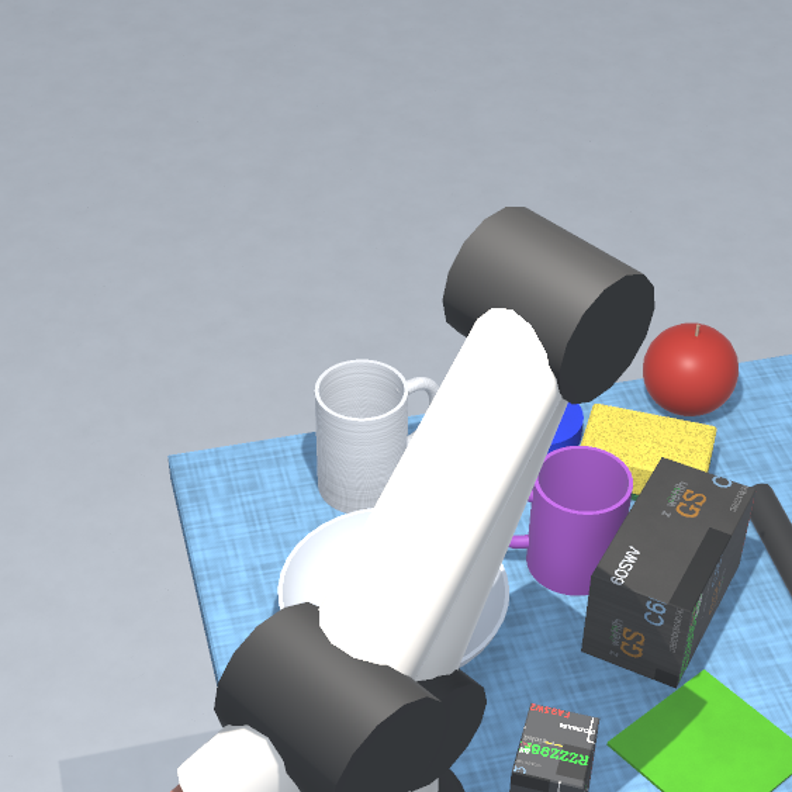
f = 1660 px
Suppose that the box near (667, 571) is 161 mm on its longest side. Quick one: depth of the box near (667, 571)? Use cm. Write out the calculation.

Actual size ≈ 16.1 cm (your figure)
Edges: (618, 664), (713, 474)
Size in the image = √((713 - 618)² + (664 - 474)²) = 212 px
Depth = focal length · actual size / size in the image = 1660 · 16.1 / 212 = 126.1 cm
